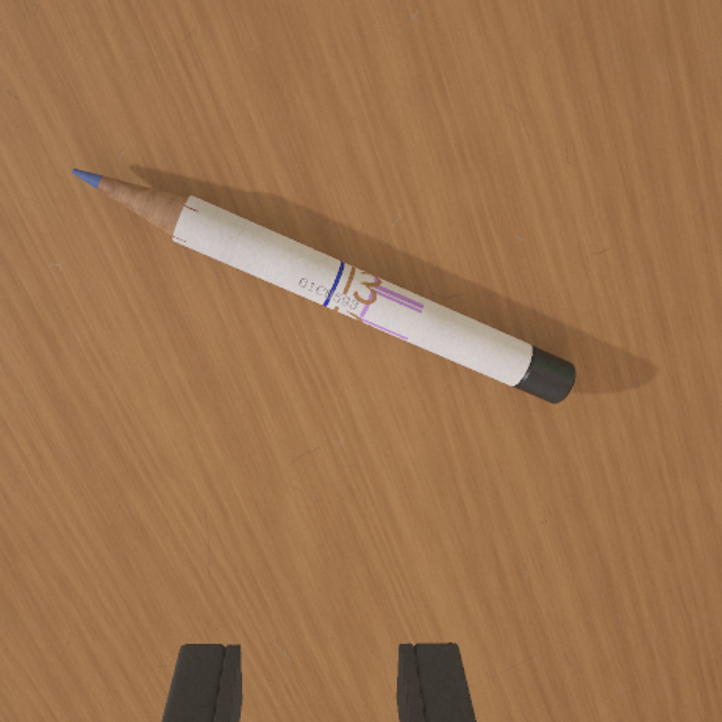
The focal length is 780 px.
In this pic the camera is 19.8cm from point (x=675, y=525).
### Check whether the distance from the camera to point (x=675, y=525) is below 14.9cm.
No.

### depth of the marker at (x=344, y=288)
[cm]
16.5cm.

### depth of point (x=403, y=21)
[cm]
15.7cm.

